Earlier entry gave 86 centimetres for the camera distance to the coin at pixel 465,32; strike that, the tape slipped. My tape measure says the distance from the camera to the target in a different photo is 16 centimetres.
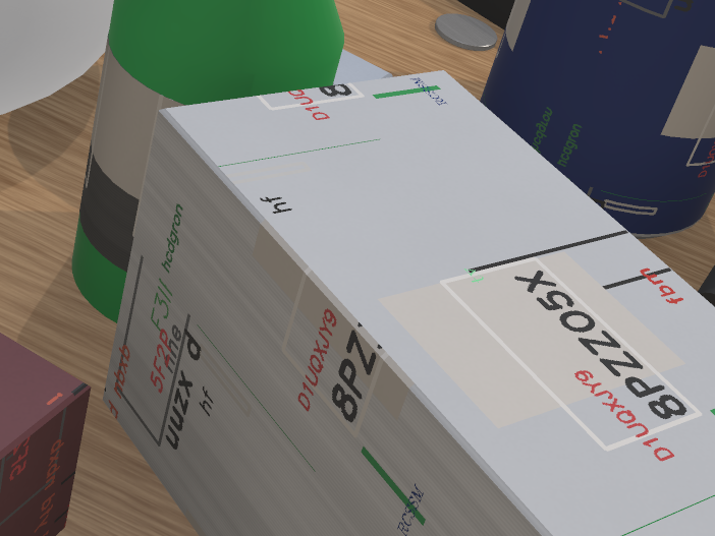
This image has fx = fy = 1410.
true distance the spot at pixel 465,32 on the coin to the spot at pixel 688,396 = 27 centimetres
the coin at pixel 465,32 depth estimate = 48 centimetres
